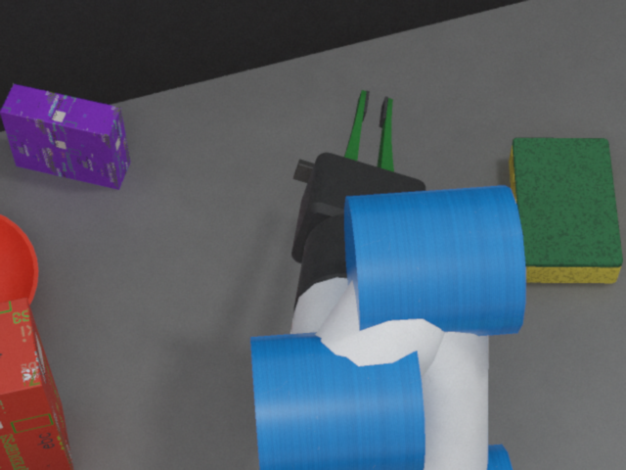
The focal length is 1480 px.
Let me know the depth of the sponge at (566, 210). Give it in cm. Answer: 110 cm
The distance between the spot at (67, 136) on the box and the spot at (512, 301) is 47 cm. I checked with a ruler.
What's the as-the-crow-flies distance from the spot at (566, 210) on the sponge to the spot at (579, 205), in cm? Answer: 1.1 cm
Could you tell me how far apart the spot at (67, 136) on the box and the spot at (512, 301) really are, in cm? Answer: 47 cm
